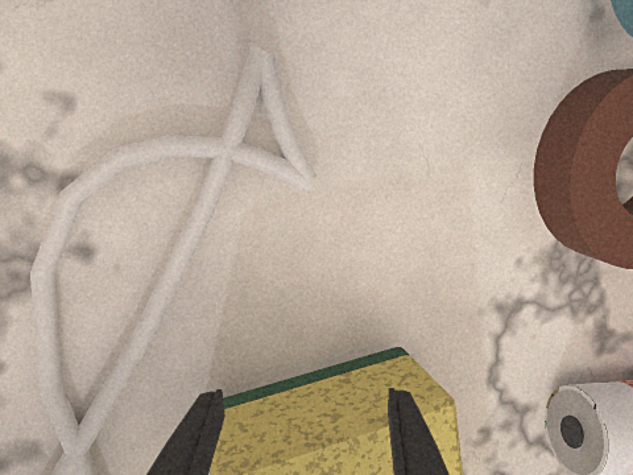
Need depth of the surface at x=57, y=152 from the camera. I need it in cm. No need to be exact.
Estimated at 15 cm.
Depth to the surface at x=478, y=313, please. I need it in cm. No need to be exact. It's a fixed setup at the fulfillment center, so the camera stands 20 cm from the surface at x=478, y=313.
It's 20 cm away.
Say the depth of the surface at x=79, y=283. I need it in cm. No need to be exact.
16 cm.
